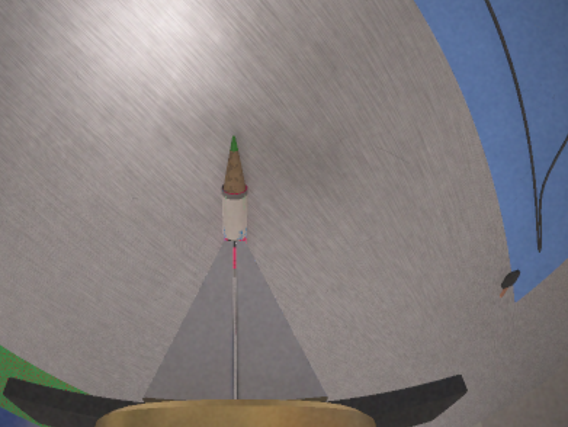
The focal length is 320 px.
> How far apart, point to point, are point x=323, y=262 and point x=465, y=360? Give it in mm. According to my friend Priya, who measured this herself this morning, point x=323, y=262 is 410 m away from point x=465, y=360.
410 m can't be right. It looks like about 409 millimetres.
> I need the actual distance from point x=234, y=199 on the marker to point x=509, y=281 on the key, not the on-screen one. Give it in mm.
Approximately 343 millimetres
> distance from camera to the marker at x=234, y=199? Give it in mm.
Approximately 183 millimetres
